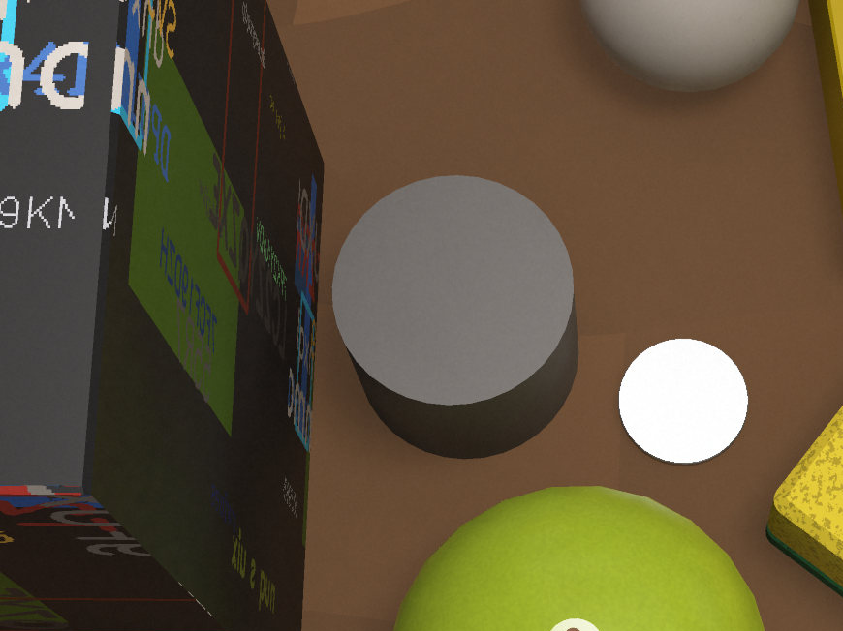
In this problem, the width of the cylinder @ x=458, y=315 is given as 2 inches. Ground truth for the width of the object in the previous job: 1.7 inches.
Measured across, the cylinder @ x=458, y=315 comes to 2 inches.
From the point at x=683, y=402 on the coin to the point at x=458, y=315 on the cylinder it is 2.6 inches.
